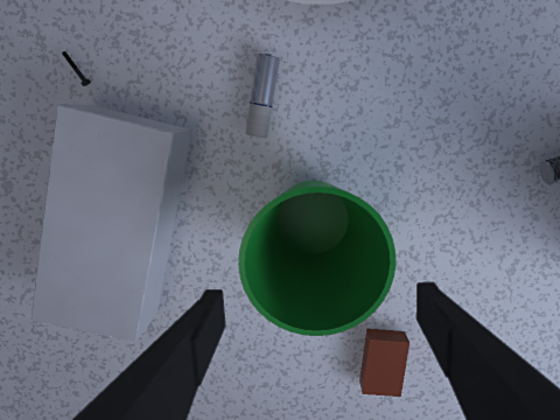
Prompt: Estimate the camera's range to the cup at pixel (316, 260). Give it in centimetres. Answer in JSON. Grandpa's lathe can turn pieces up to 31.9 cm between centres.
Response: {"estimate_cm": 29.4}

